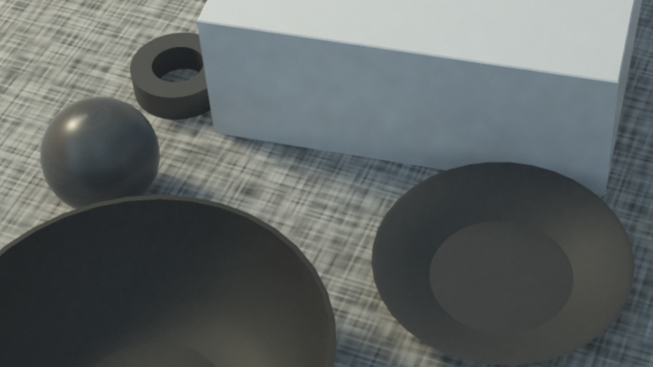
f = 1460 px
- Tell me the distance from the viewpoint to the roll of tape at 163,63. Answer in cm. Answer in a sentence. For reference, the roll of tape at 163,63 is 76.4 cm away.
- You said it's 76.4 cm.
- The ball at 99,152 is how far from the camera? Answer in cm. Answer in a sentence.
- It's 66.4 cm away.
